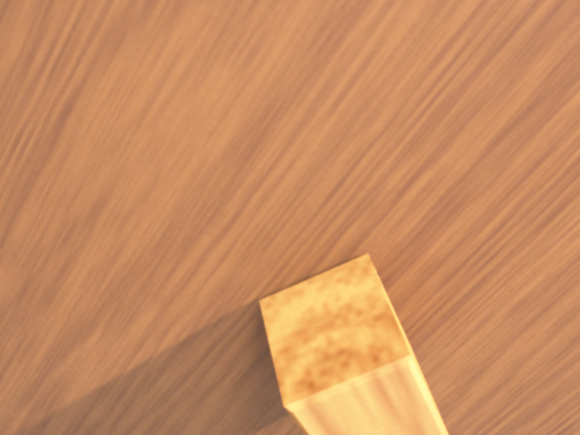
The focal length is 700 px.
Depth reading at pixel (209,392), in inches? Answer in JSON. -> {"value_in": 8}
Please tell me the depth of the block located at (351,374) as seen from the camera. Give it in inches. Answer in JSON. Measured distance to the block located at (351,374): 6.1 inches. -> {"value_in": 6.1}
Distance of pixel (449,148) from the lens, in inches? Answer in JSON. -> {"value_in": 6.5}
